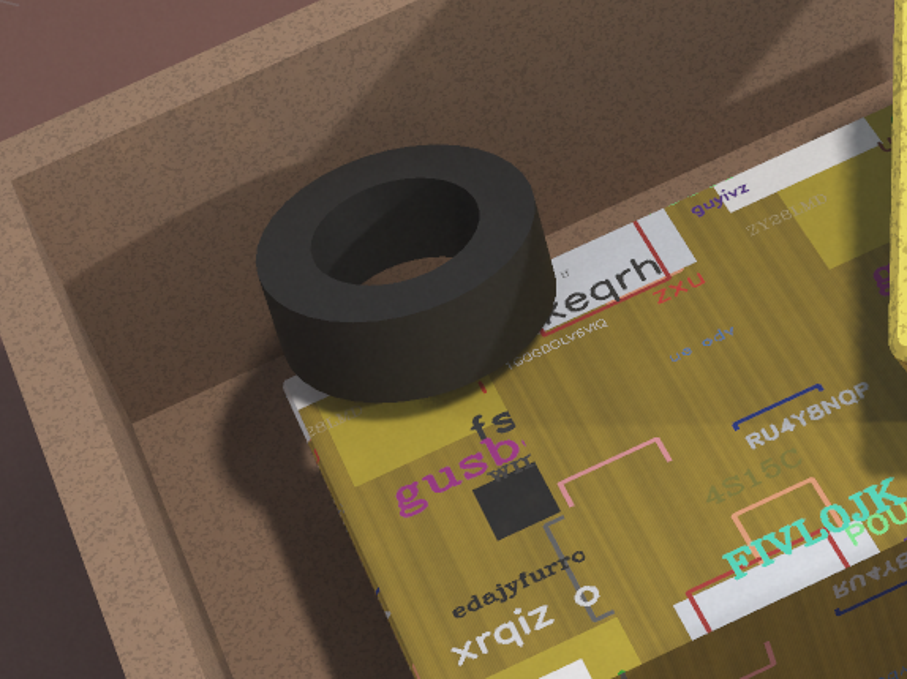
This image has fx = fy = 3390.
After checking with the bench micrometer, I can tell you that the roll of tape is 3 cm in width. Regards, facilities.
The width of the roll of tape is 3 cm.
